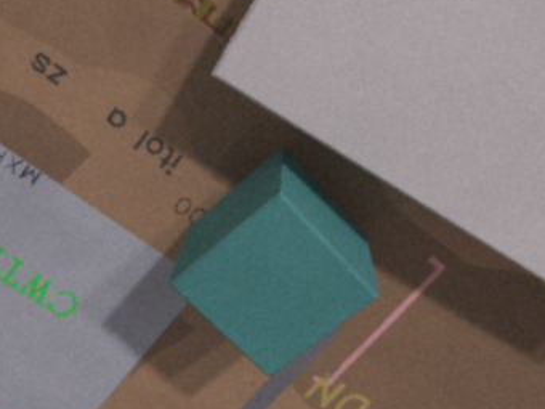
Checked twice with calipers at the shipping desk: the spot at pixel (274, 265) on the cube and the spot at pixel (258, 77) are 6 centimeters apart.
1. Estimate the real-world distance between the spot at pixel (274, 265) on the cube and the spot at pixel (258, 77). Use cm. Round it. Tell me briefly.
I get 6 centimeters.
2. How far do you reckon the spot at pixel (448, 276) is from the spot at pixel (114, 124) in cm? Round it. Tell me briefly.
14 centimeters
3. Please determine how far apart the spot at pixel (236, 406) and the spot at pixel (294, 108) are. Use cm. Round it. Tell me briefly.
Straight line: 15 centimeters.
